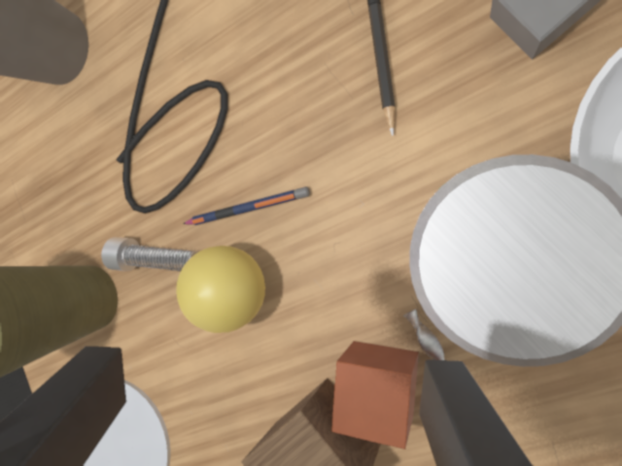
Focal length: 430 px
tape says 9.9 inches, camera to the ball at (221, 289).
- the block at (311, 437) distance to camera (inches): 9.3
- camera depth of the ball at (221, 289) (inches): 9.9
